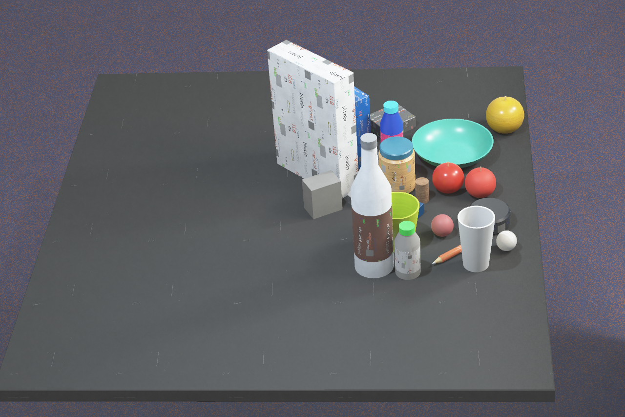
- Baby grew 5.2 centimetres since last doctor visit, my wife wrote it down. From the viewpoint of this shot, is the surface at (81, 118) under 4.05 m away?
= no
